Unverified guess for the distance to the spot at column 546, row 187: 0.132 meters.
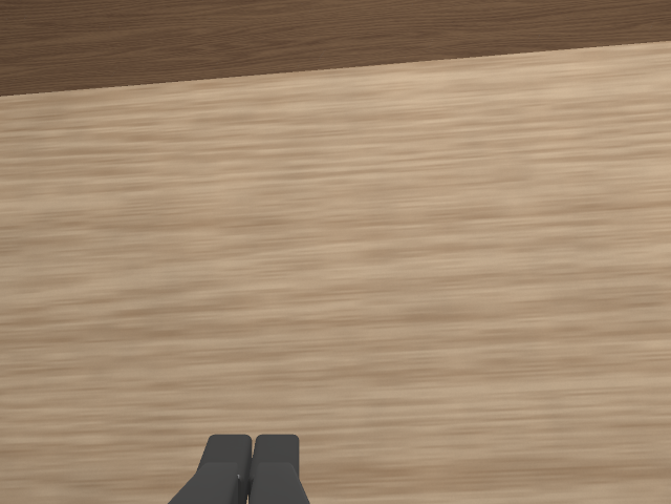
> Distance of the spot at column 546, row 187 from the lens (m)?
0.441 meters
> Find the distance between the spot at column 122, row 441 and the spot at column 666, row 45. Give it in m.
0.429 meters
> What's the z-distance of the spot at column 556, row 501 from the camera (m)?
0.381 meters
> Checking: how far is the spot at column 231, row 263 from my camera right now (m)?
0.436 meters
